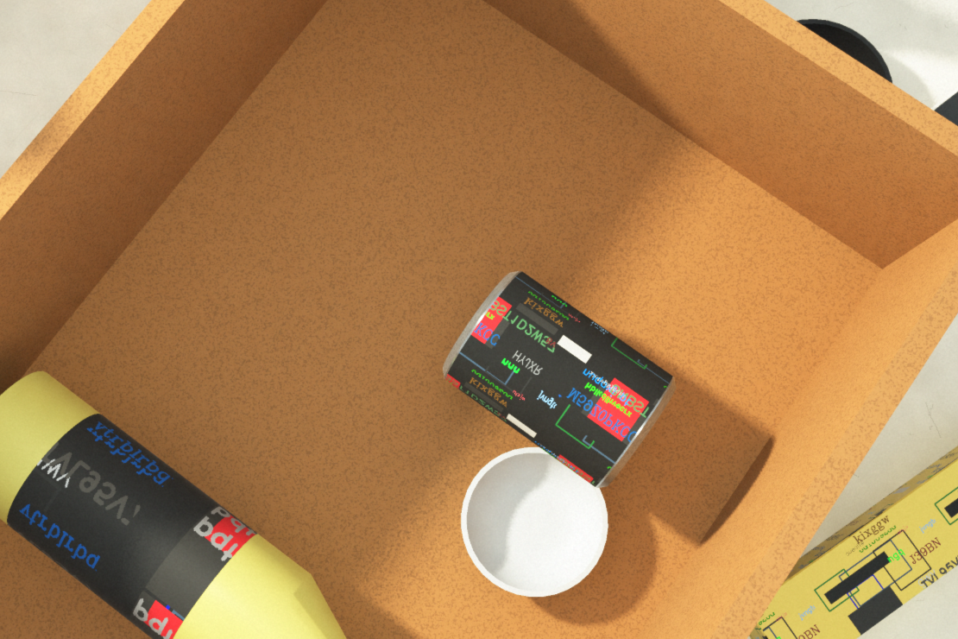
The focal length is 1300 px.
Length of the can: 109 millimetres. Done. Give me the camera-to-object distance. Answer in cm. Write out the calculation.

True size ≈ 10.9 cm, as given
Endpoints: (472, 318), (643, 438)
Size in the image = √((643 − 472)² + (438 − 318)²) = 209 px
Distance = focal length × true size ÷ size in the image = 1300 × 10.9 ÷ 209 = 67.8 cm
